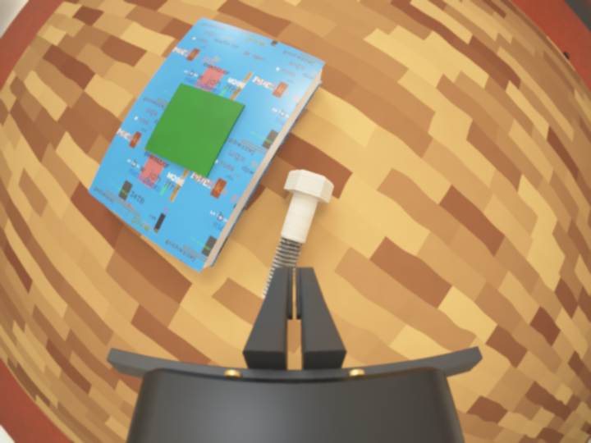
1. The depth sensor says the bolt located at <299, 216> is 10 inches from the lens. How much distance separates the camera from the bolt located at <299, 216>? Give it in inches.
That's 10 inches.
